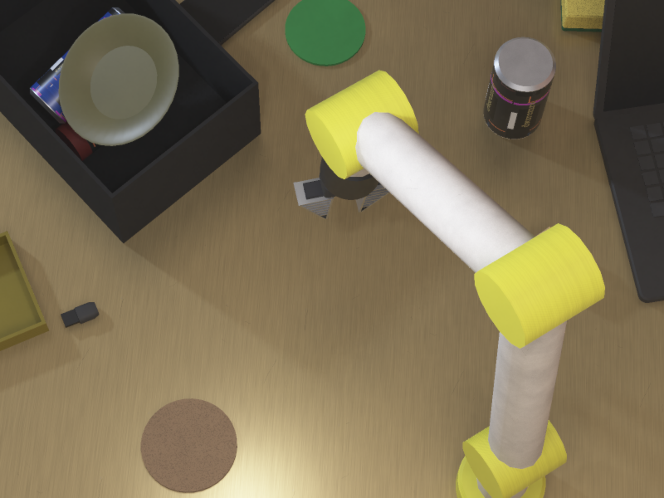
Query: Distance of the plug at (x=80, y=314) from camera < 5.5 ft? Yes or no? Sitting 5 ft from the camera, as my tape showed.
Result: Yes.
